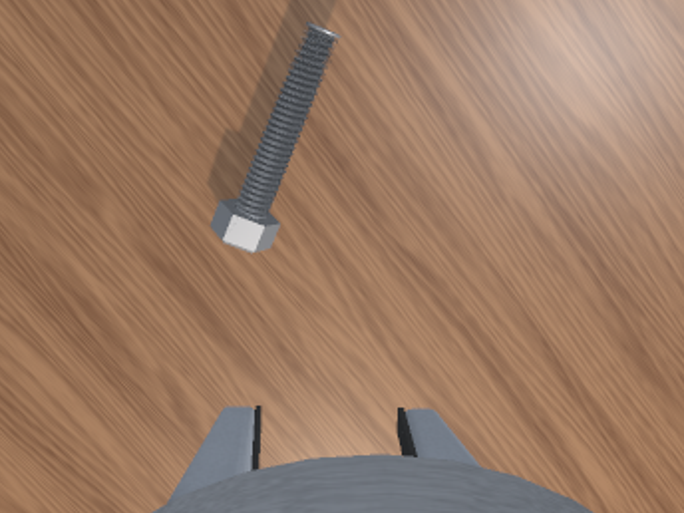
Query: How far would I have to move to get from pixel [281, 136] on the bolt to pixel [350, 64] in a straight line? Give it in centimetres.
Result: roughly 4.5 centimeters
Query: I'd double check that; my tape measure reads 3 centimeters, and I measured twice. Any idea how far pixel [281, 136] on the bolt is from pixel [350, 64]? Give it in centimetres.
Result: 3 centimeters
